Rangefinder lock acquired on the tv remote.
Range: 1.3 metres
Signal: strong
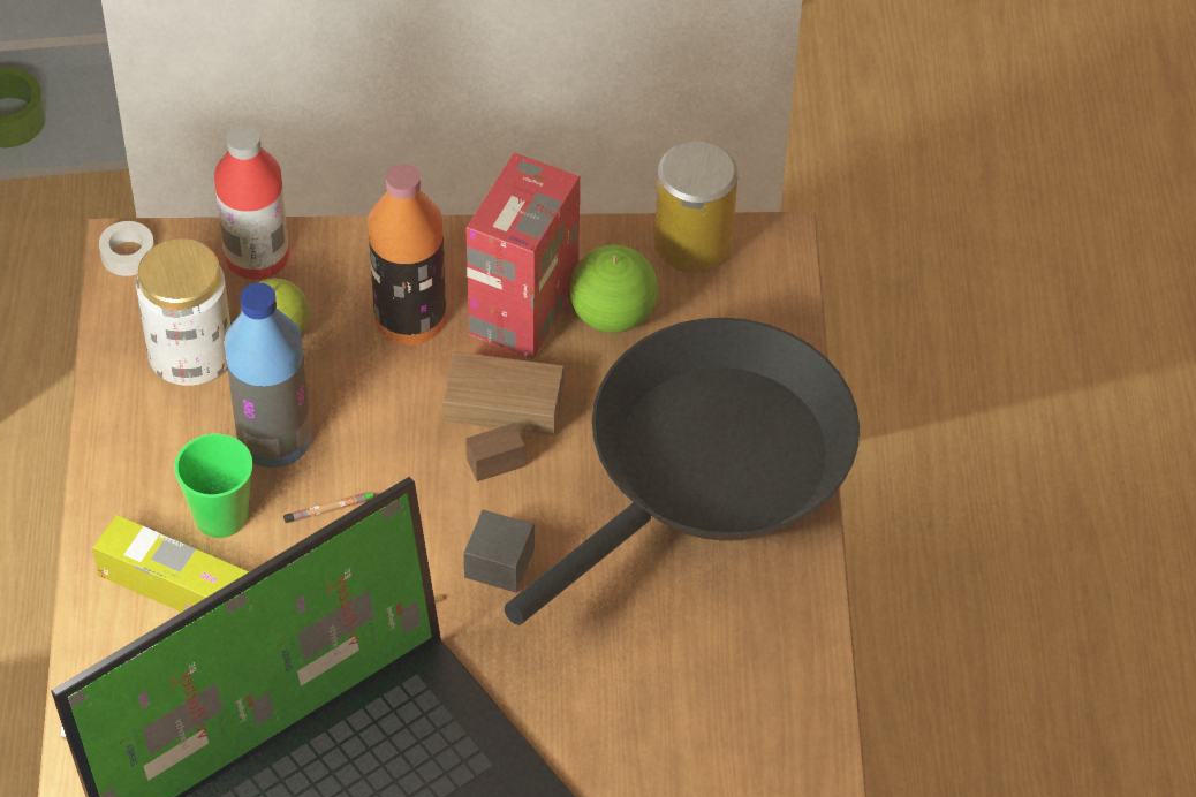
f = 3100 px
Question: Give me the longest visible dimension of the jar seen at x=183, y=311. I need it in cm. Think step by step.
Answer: Distance from the camera: about 279.5 cm
Opposite edges: (173, 239), (197, 383)
Apparent span = sqrt((197 - 173)^2 + (383 - 239)^2) = 146 px
Actual span = distance from the camera * apparent span / focal length = 279.5 * 146 / 3100 = 13.2 cm
